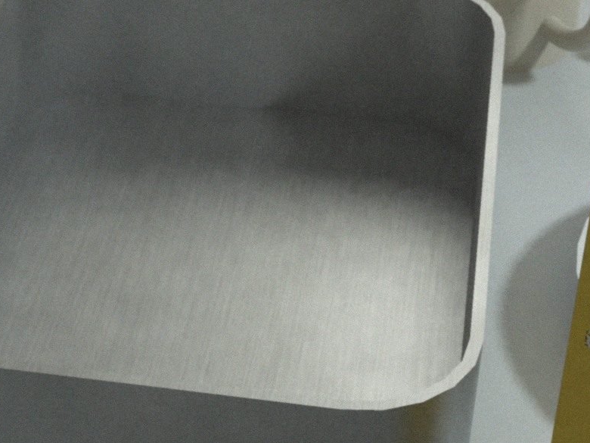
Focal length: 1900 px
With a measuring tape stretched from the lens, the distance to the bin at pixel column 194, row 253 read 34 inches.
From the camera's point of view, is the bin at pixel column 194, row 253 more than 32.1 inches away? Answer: Yes.
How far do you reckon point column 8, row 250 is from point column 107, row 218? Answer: 2 inches
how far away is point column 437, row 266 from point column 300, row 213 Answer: Straight line: 2.9 inches.
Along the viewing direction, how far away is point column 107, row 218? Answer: 34.7 inches from the camera.
